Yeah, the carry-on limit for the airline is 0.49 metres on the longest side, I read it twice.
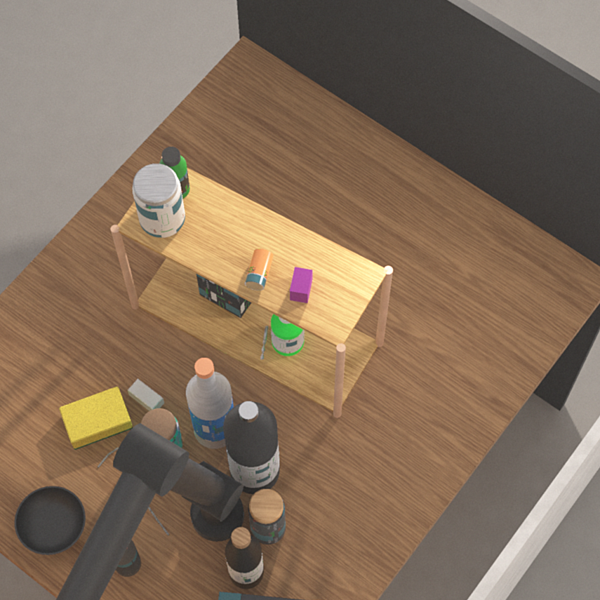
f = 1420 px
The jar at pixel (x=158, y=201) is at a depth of 2.26 metres.
